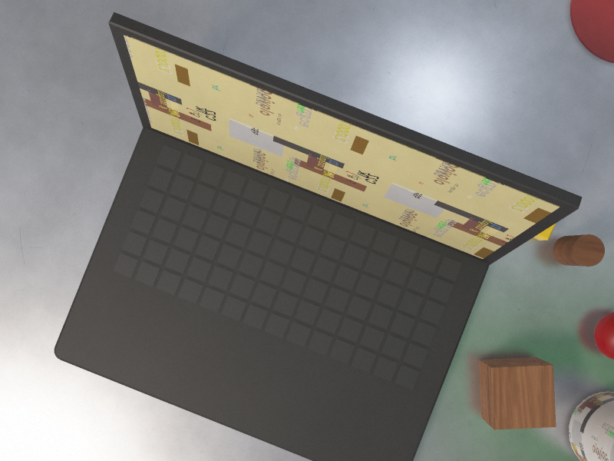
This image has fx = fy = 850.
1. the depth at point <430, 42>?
About 71.1 centimetres
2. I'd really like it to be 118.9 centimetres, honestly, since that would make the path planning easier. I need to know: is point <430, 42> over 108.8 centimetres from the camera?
No
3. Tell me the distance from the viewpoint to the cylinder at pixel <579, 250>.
About 65.3 centimetres
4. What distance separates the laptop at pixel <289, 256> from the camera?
About 69.3 centimetres
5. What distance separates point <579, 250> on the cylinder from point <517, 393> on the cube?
About 11.9 centimetres
